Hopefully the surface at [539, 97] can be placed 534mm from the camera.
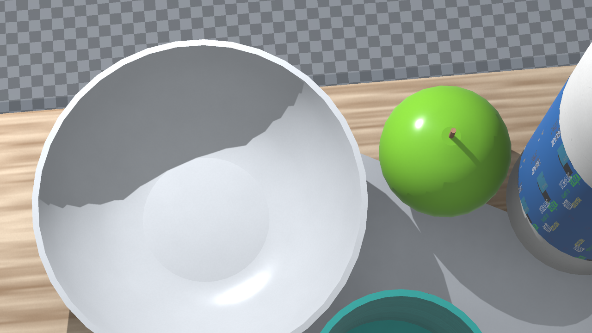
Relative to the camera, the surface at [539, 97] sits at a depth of 732mm.
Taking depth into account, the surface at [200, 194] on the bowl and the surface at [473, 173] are 140mm apart.
